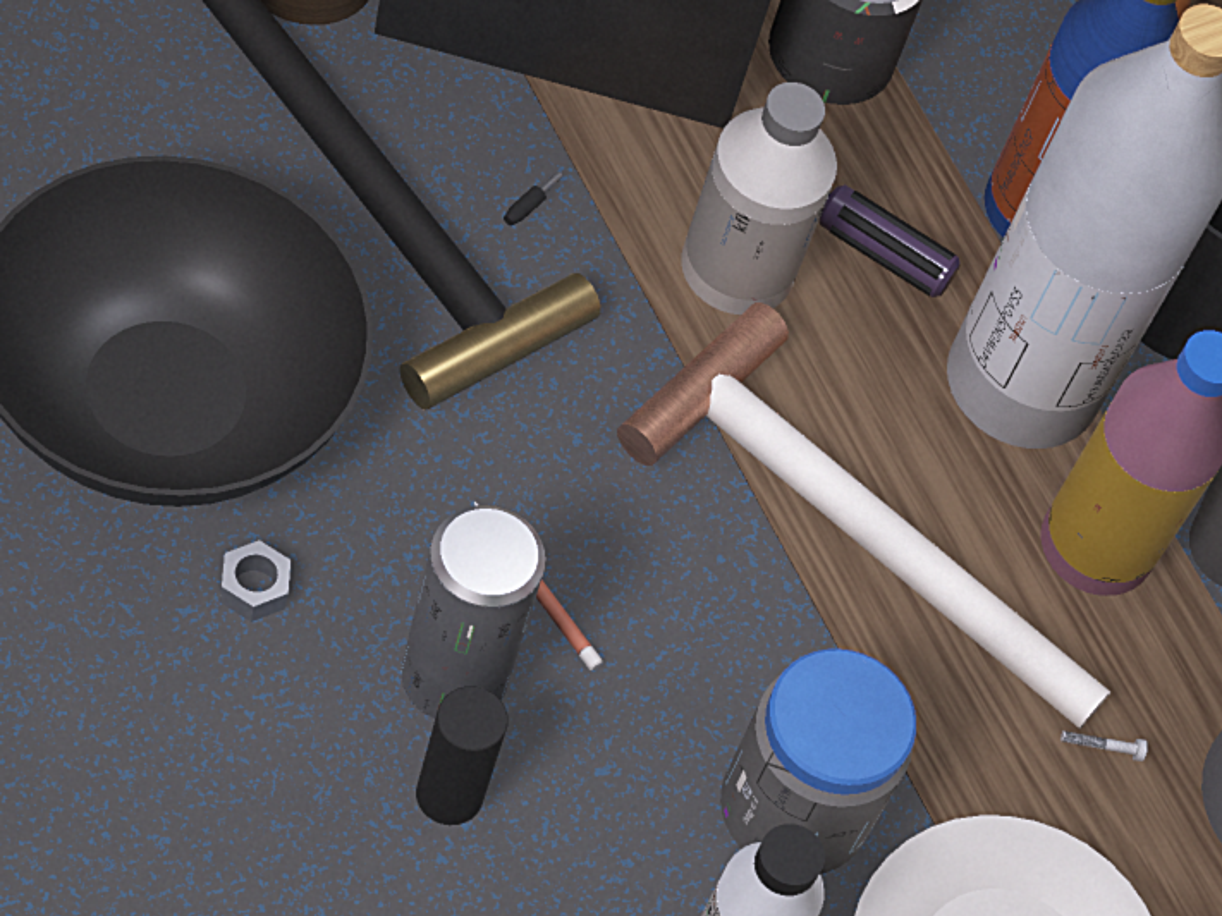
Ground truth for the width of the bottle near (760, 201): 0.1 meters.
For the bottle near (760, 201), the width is 0.1 meters.
